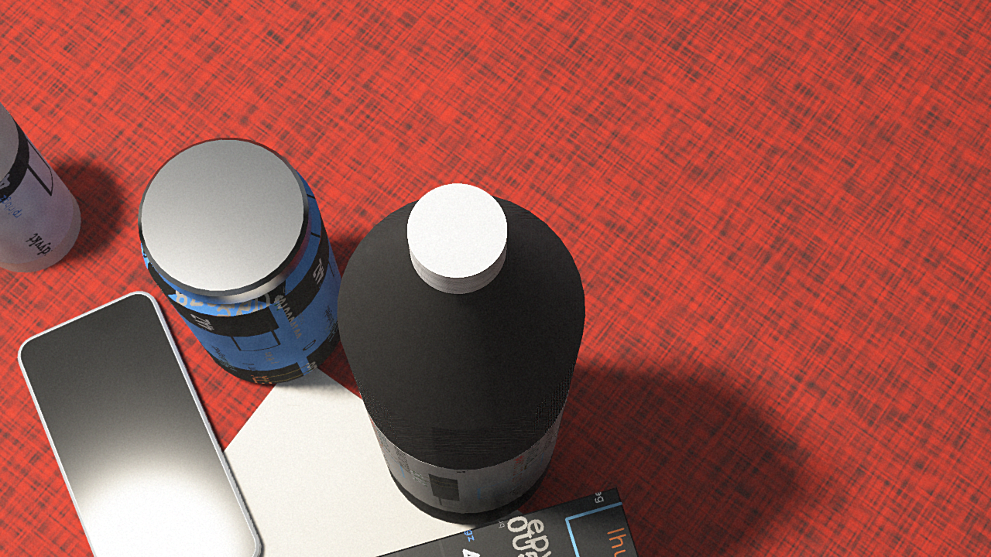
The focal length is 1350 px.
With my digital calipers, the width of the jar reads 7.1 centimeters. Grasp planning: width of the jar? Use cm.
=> 7.1
